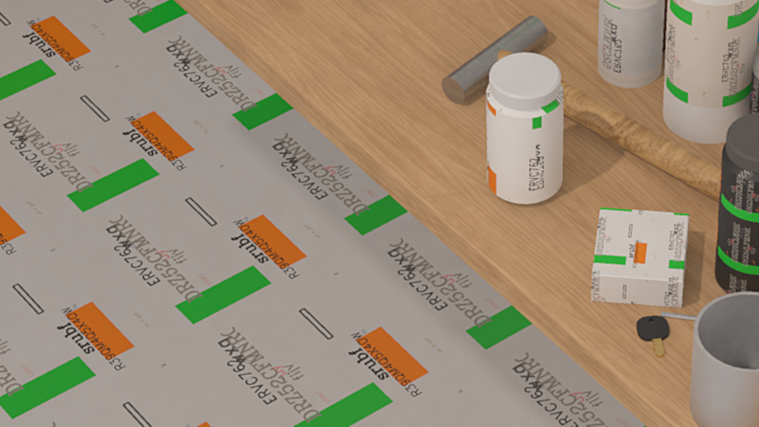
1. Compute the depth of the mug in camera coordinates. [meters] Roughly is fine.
About 2.2 metres.
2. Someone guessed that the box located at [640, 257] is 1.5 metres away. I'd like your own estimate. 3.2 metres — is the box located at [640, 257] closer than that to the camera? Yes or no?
yes
